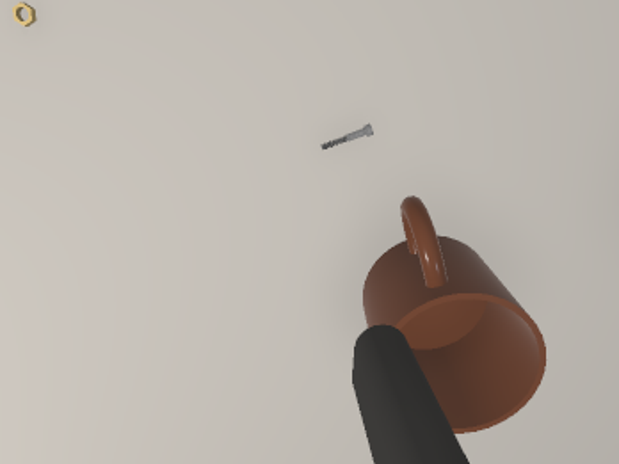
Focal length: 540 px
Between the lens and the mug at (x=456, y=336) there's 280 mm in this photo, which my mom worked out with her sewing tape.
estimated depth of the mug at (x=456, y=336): 280 mm.
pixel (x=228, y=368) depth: 290 mm.
